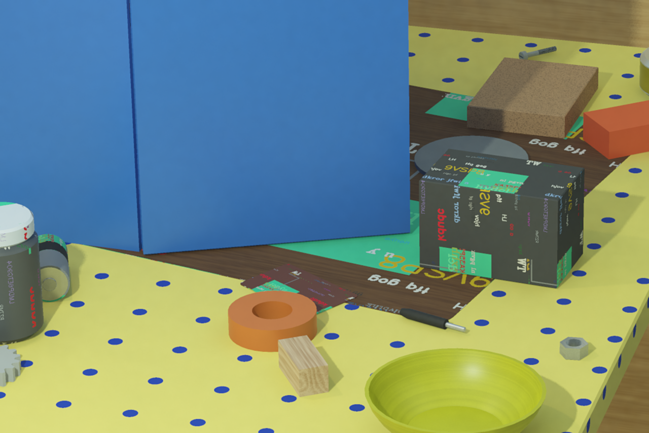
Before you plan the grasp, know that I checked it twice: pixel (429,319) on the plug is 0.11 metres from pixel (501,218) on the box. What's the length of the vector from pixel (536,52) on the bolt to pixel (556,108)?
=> 0.17 metres.
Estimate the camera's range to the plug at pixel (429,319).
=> 2.3 metres.
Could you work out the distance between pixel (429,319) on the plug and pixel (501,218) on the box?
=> 0.11 metres.
